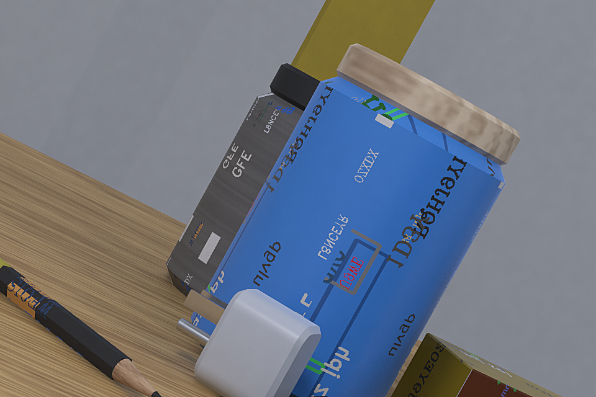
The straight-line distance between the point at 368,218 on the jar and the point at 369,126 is 0.034 m.
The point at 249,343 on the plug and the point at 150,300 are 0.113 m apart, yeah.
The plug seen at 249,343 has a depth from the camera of 0.521 m.
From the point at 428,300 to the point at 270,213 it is 0.069 m.
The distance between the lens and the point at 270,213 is 0.577 m.
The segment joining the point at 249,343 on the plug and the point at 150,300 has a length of 0.113 m.
